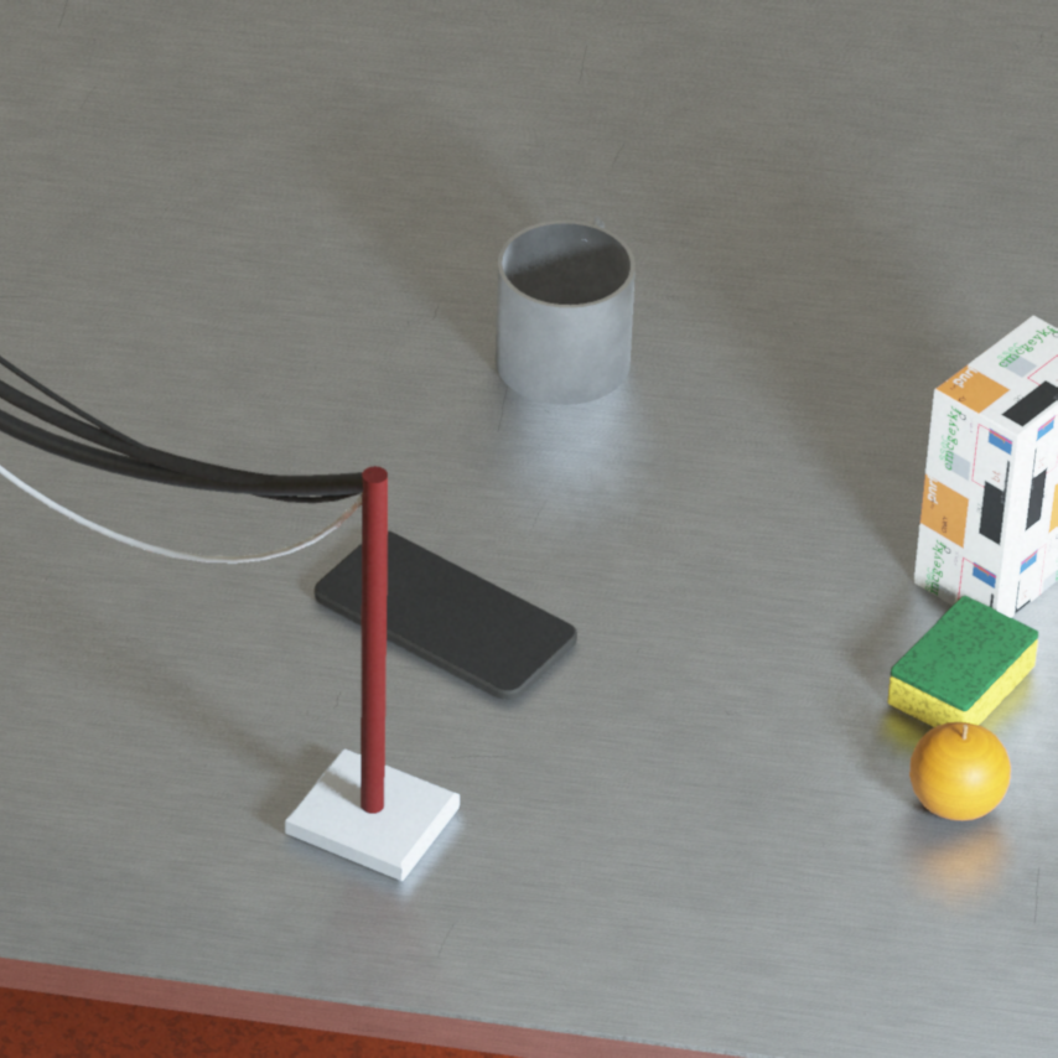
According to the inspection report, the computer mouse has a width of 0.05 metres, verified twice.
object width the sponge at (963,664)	0.06 metres
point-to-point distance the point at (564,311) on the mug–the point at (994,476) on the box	0.33 metres
